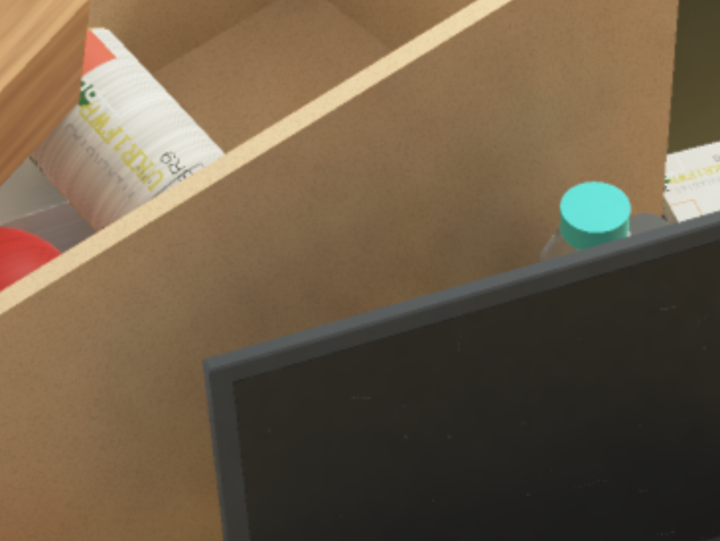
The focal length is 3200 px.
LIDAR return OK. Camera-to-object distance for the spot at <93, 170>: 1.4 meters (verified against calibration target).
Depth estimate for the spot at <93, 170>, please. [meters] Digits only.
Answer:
1.4
